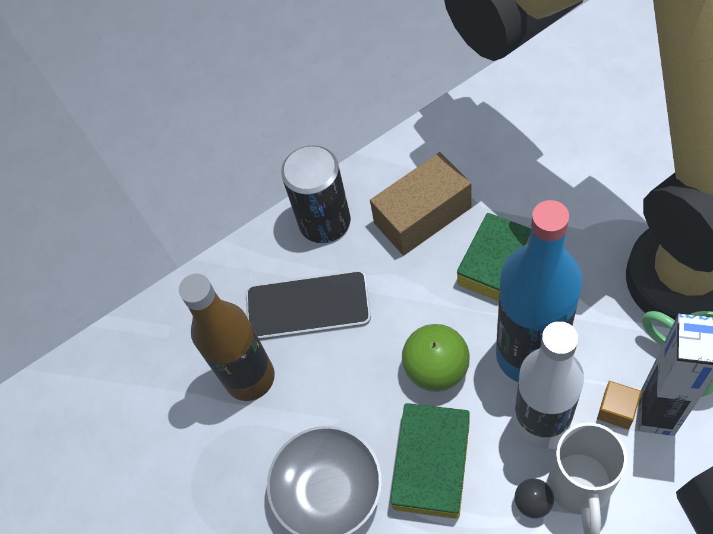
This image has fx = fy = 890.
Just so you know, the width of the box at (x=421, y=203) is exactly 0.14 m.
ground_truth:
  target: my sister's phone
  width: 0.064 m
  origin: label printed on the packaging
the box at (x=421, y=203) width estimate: 0.14 m.
